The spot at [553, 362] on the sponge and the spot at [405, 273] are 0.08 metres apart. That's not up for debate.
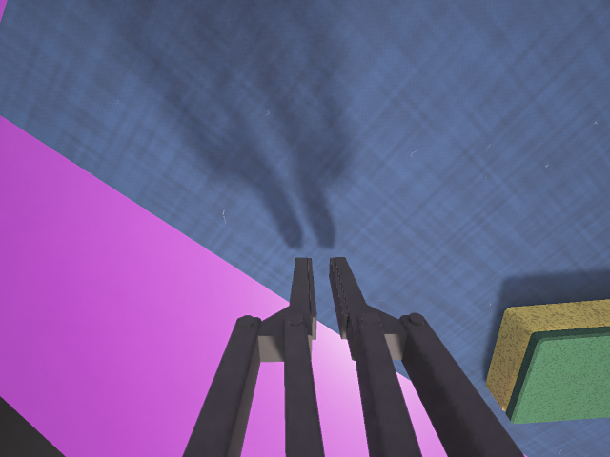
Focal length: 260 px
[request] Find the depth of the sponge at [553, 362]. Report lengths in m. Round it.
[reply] about 0.12 metres
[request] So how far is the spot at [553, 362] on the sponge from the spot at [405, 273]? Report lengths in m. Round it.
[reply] 0.08 metres
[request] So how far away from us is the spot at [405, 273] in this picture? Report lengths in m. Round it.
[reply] about 0.13 metres
